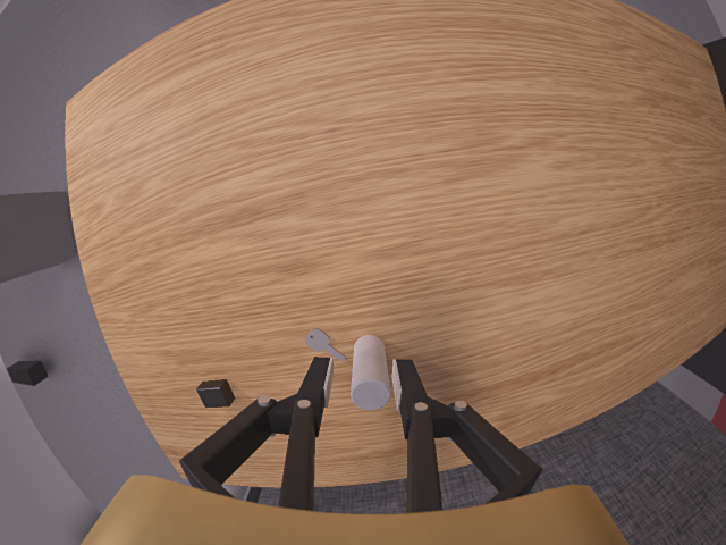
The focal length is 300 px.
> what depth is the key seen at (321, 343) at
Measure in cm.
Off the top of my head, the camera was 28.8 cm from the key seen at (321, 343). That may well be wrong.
29.9 cm
